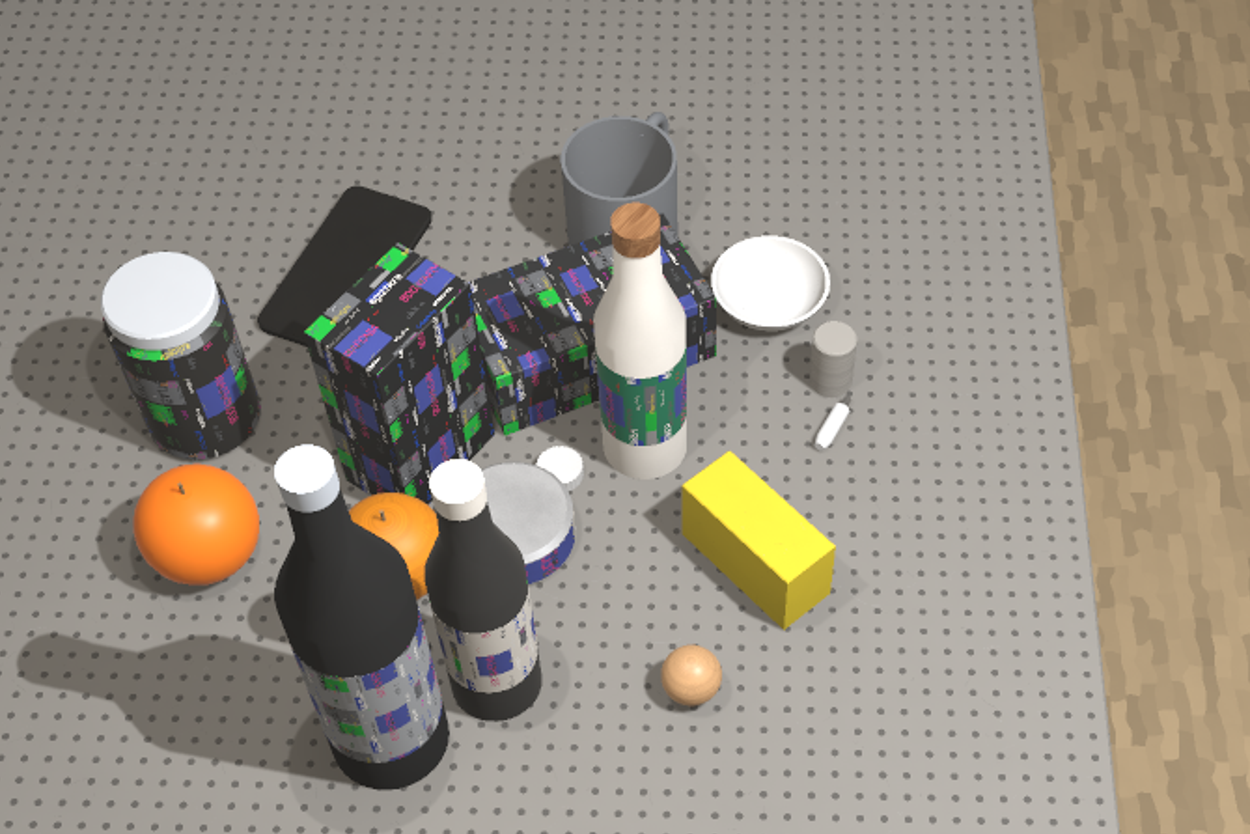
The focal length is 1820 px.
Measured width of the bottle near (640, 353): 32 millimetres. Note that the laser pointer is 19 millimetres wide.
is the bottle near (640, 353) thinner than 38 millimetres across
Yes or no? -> yes
